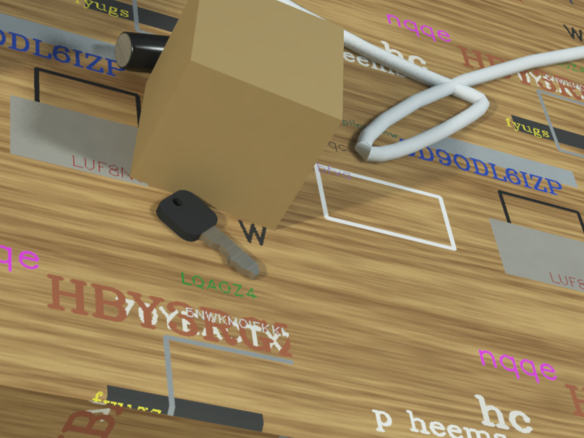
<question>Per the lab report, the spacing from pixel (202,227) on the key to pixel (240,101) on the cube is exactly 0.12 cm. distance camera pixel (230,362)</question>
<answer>52.4 cm</answer>
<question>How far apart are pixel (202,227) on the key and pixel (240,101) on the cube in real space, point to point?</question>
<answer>0.12 cm can't be right. It looks like about 4.8 cm.</answer>
